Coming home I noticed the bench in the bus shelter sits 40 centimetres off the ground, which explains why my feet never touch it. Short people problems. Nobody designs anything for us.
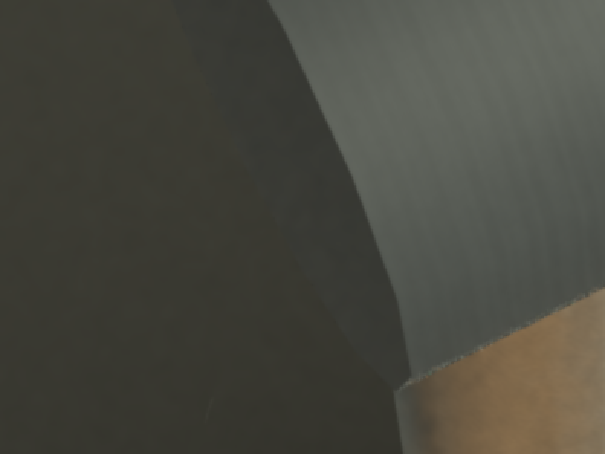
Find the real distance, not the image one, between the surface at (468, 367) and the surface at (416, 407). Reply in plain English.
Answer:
Around 2.7 centimetres, point to point.
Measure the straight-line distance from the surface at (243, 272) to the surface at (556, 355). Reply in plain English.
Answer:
That's roughly 145.1 centimetres.
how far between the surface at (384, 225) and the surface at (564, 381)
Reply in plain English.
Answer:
Around 6.6 centimetres.
